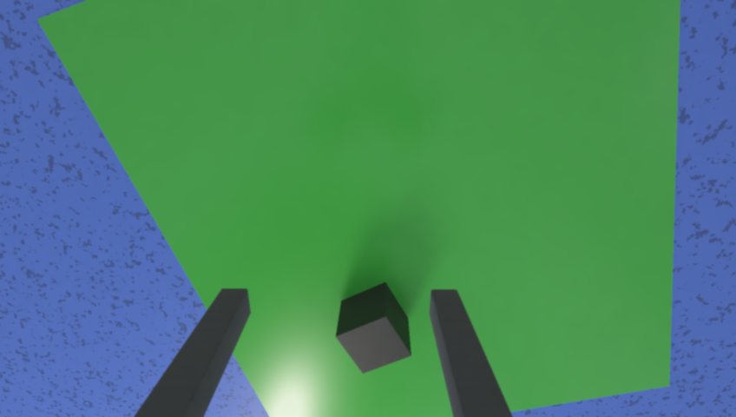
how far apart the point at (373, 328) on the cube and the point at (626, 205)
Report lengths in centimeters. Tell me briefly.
I get 17.4 centimetres.

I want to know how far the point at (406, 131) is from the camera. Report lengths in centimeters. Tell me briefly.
Roughly 22.6 centimetres.

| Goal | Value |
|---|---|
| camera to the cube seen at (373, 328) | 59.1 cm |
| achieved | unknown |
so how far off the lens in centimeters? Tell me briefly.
Estimated at 24.3 centimetres.

